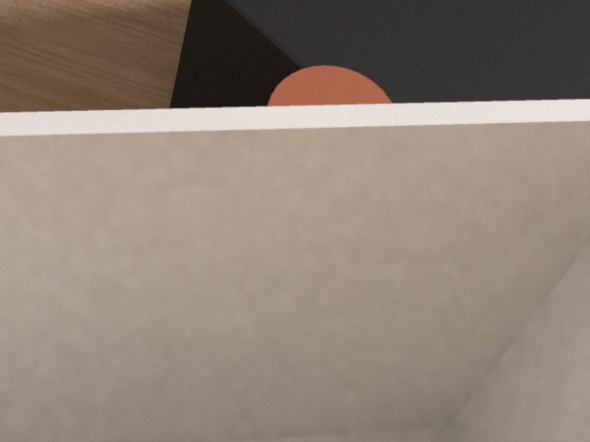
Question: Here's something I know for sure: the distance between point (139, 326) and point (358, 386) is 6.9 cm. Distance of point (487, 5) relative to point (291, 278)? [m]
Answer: roughly 0.105 metres

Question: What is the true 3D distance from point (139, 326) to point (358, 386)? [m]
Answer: 0.069 metres

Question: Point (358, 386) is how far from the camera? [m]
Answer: roughly 0.361 metres

